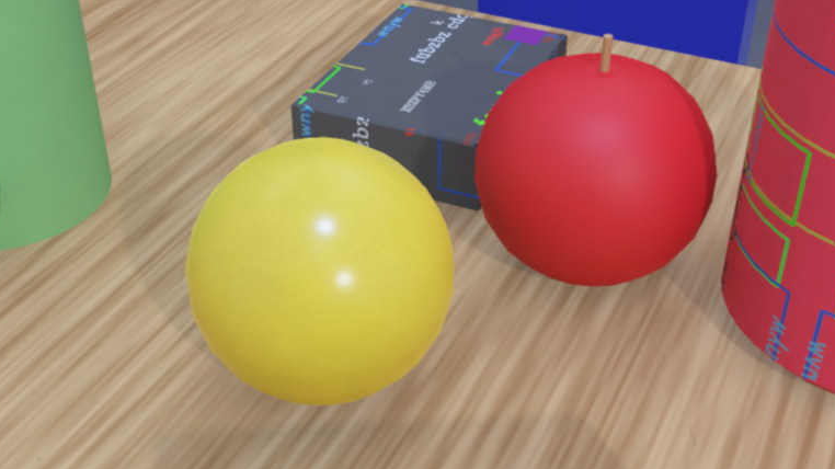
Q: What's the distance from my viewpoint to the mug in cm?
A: Approx. 32.1 centimeters.
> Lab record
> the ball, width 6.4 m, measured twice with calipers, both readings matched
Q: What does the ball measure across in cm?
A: I think there's been a mix-up: it looks like 6.4 centimeters, not 6.4 m.
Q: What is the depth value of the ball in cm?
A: Approx. 25.6 centimeters.
